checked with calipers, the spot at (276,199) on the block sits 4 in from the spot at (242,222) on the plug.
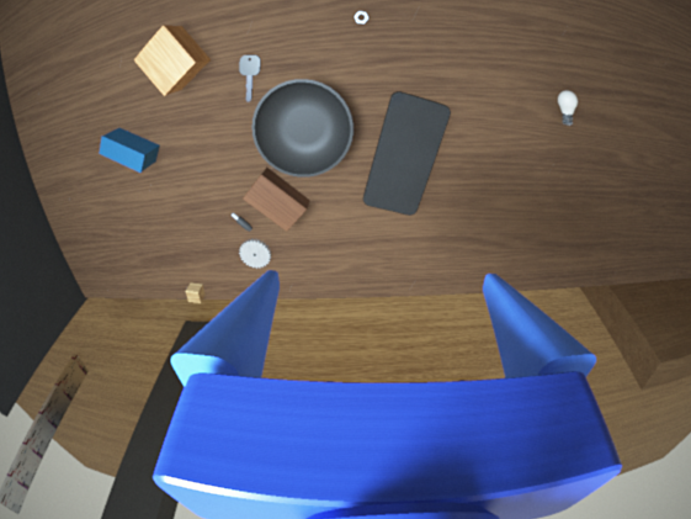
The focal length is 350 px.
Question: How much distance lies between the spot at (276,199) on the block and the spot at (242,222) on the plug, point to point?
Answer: 4 in.

